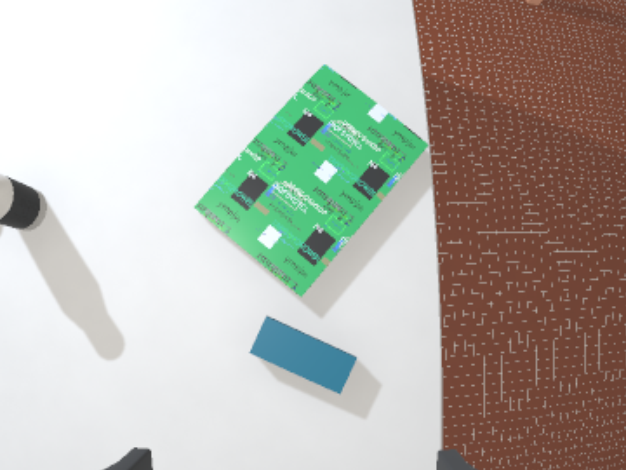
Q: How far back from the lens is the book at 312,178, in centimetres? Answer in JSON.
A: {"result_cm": 47.4}
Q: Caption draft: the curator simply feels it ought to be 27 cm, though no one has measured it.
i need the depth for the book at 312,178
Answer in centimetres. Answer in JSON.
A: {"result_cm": 47.4}
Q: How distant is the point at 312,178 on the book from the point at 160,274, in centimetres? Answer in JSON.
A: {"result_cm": 17.5}
